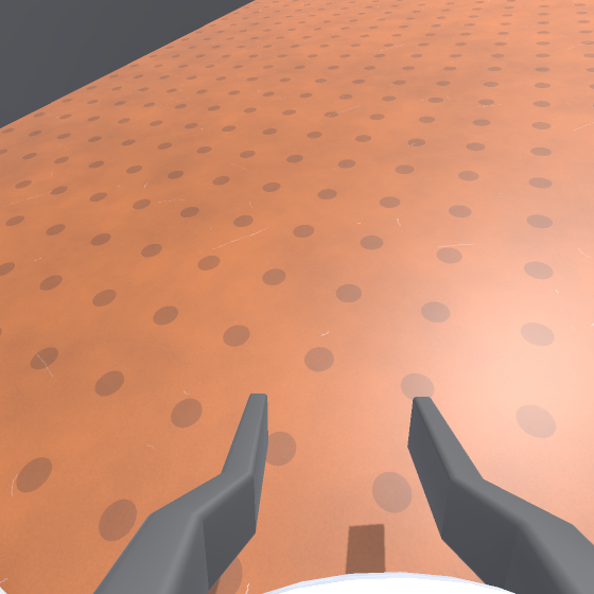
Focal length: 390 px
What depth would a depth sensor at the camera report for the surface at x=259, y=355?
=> I'd estimate 6.7 inches.
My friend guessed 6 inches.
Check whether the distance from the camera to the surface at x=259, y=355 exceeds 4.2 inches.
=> yep
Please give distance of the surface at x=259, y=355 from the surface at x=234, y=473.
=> Around 3.6 inches, point to point.
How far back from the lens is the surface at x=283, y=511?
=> Somewhere near 4.9 inches.
